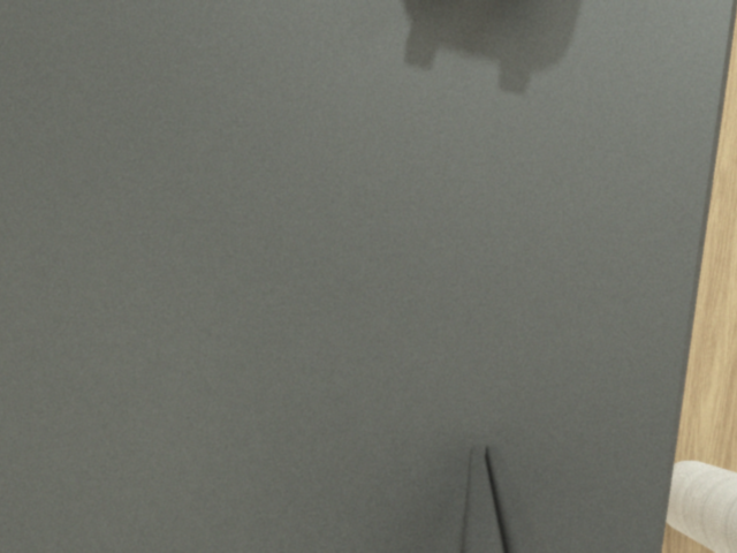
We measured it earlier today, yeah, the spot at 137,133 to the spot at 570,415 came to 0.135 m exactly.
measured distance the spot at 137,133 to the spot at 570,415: 0.135 m
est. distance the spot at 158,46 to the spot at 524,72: 0.099 m
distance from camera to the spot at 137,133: 0.203 m
